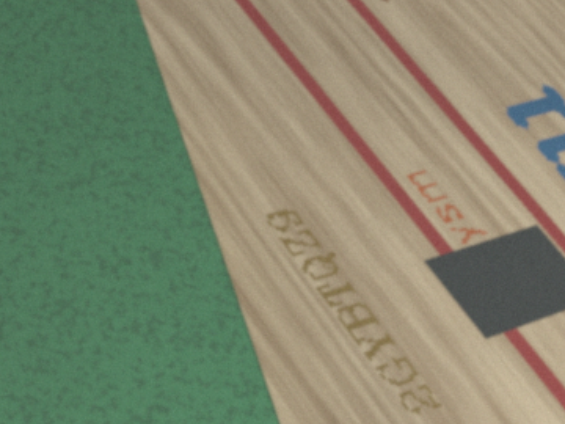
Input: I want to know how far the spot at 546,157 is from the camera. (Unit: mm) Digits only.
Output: 330
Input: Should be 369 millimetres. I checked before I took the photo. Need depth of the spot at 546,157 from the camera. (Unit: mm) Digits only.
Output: 369
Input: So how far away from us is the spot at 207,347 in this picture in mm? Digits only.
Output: 257
